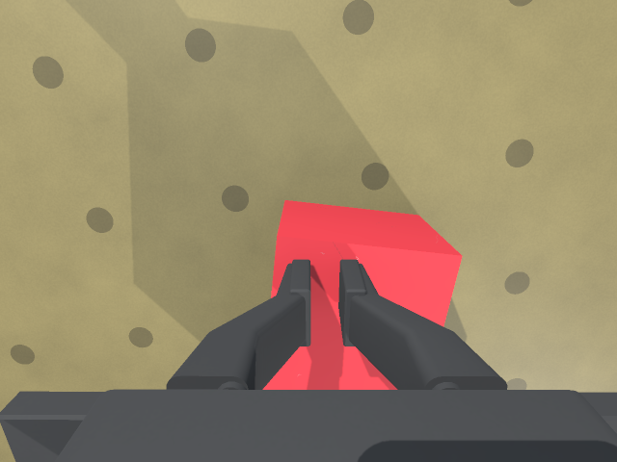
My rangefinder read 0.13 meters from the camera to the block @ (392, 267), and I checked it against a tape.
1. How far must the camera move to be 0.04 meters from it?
0.09 meters
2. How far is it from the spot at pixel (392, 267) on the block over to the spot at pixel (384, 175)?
0.058 meters
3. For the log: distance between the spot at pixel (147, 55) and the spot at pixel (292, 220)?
0.094 meters
